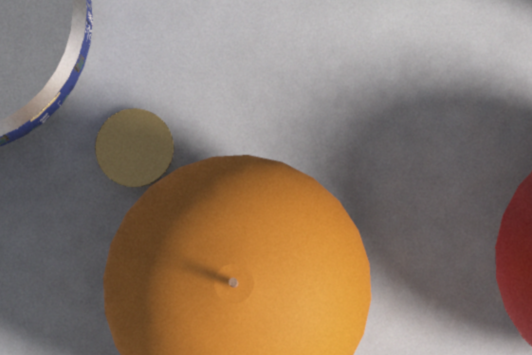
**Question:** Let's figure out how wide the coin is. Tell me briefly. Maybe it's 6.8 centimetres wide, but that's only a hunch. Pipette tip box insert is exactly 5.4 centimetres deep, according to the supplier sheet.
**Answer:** The coin: about 2.5 centimetres.

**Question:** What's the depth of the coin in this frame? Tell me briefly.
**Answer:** I'd say 112.9 centimetres.

